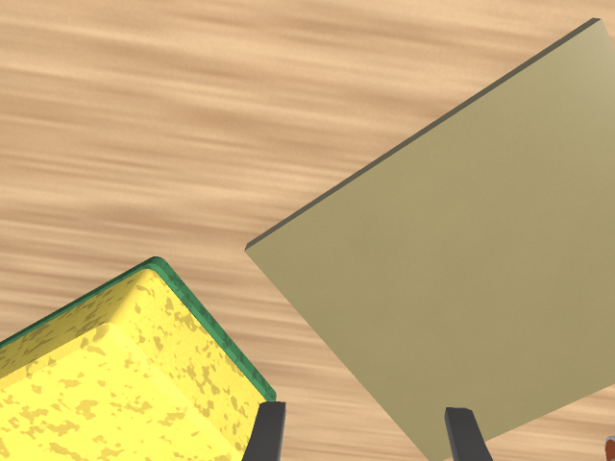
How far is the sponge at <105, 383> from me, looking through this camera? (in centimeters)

11.9 cm from the camera.

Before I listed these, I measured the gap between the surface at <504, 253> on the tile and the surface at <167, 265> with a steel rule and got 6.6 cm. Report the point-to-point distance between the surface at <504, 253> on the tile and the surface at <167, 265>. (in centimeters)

It's 6.6 cm, as stated.

